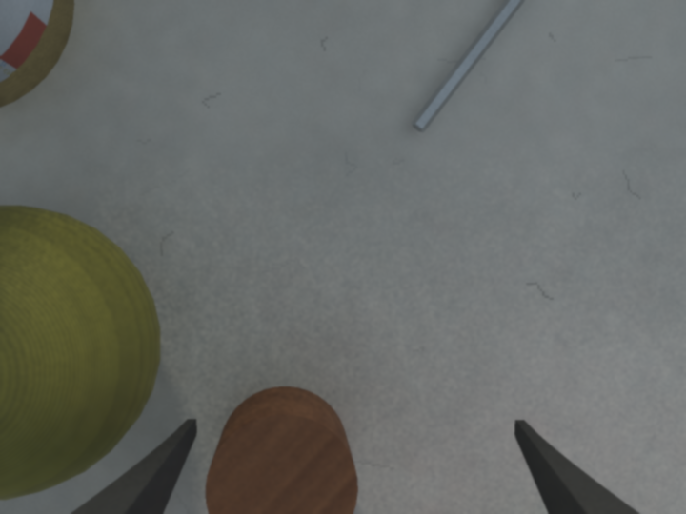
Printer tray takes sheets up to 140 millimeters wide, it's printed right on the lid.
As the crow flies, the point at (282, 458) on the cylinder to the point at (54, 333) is 64 millimeters.
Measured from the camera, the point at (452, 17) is 186 millimeters away.
